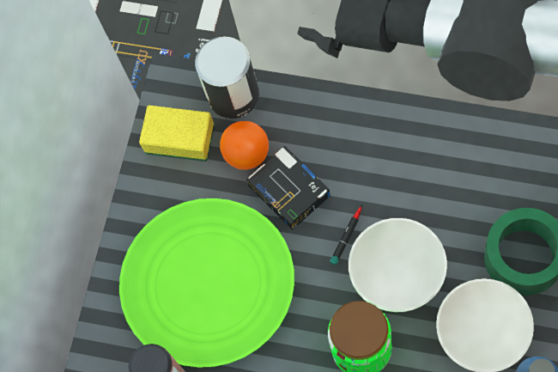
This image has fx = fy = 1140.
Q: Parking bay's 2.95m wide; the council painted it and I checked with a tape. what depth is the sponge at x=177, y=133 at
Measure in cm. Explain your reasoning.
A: Actual span ≈ 9.6 cm
Opposite edges: (142, 129), (211, 137)
Span in the image = sqrt((211 - 142)^2 + (137 - 129)^2) = 69 px
Depth = focal length * actual span / span in the image = 1140 * 9.6 / 69 = 158.6 cm
